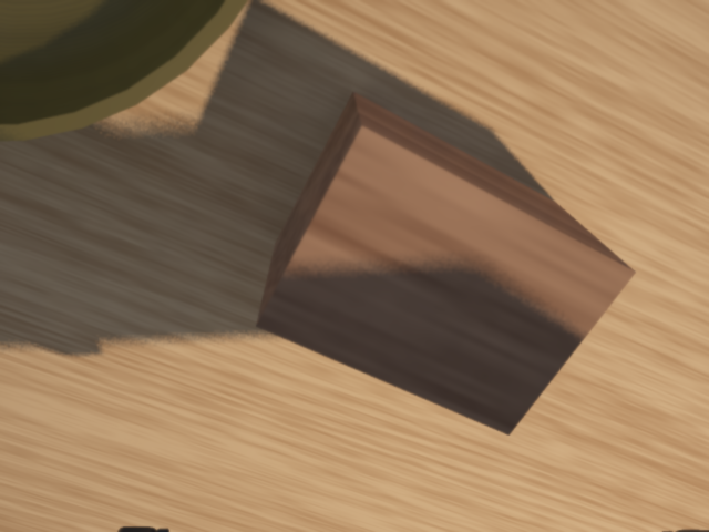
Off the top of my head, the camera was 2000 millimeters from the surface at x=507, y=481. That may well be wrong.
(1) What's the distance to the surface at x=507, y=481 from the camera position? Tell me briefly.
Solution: It's about 195 millimeters away.
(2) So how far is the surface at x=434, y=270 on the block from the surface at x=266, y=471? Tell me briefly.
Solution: About 108 millimeters apart.
